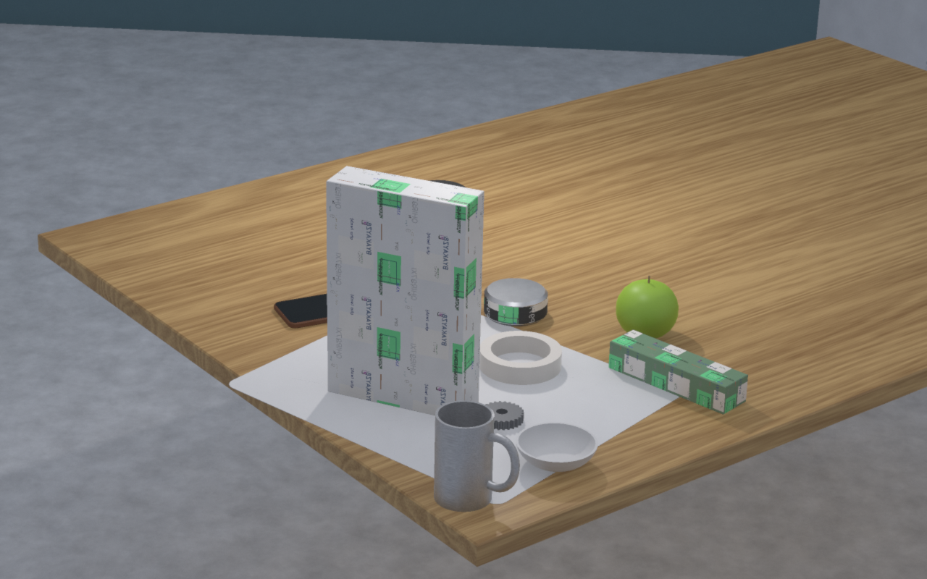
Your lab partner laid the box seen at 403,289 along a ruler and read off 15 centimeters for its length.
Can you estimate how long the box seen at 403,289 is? 15 centimeters
